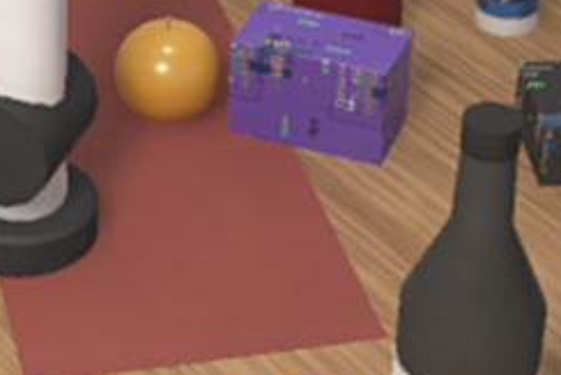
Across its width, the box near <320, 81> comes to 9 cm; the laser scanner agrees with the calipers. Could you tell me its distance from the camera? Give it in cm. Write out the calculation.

Actual size ≈ 9.0 cm, as given
Edges: (231, 64), (406, 100)
Size in the image = √((406 − 231)² + (100 − 64)²) = 179 px
Focal length ≈ 2110 px
Depth = focal length × actual size ÷ size in the image = 2110 × 9.0 ÷ 179 = 106.1 cm
